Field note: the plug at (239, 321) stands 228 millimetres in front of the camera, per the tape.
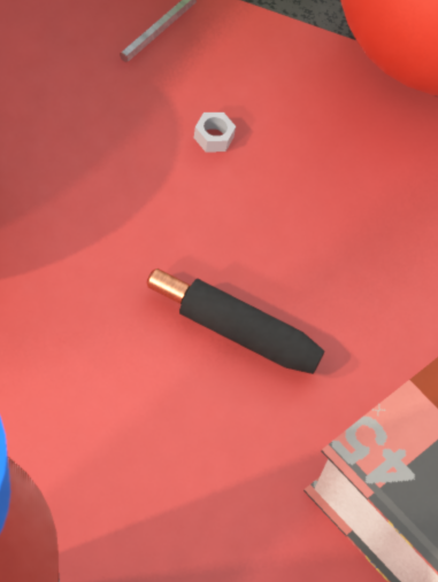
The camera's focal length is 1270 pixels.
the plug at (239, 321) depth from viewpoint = 228 millimetres
